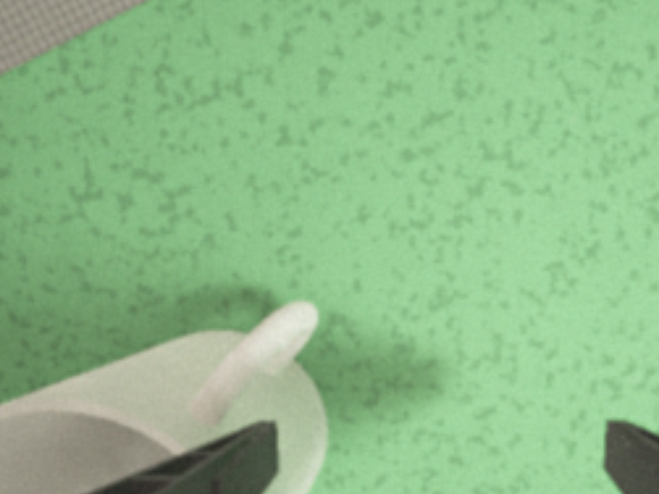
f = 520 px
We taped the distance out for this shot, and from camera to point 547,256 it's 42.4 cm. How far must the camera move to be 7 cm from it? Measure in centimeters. That comes to 35.4 cm.
